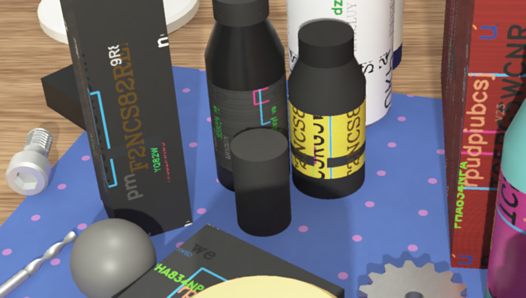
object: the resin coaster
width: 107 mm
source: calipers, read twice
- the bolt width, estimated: 22 mm
